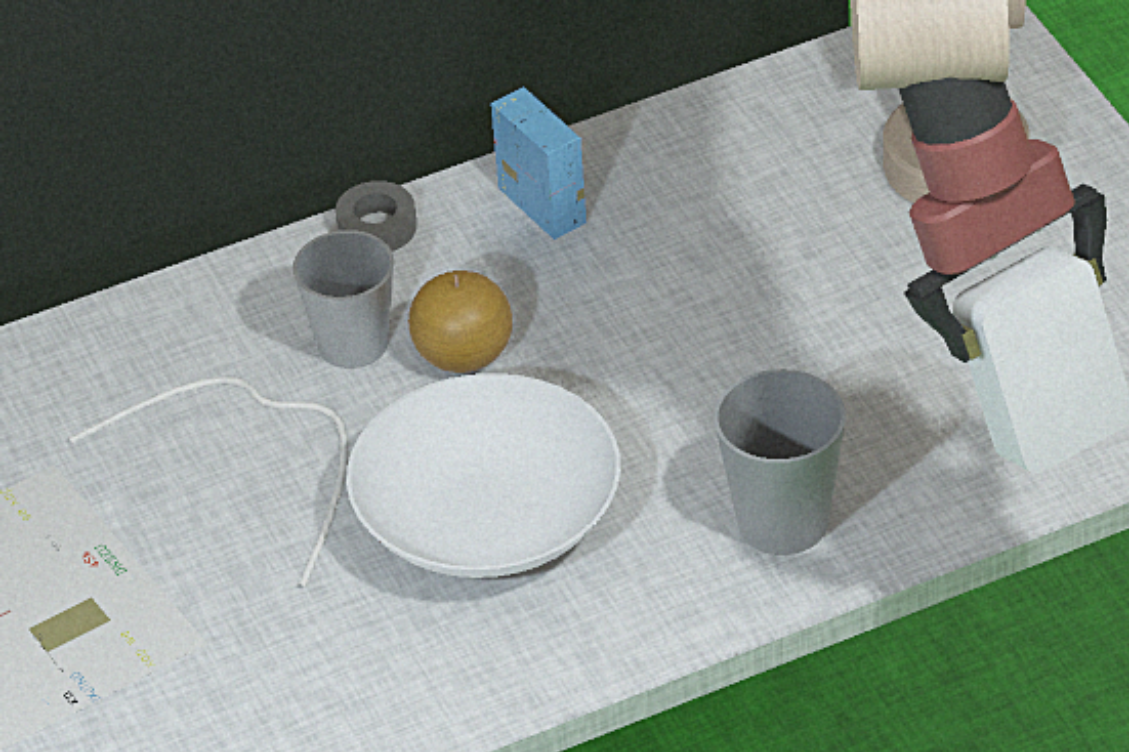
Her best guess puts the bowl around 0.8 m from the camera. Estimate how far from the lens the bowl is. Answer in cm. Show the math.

True span ≈ 18.4 cm
Endpoints: (347, 475), (617, 475)
Span in the image = 617 - 347 = 270 px
Focal length ≈ 4780 px
Depth = focal length × true span / span in the image = 4780 × 18.4 / 270 = 325.7 cm
